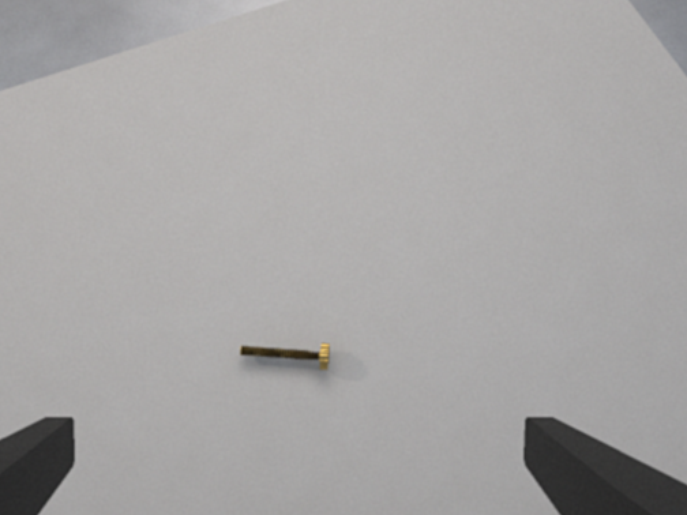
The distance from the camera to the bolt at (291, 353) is 8 in.
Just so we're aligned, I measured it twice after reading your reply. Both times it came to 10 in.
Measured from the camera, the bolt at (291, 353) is 10 in away.
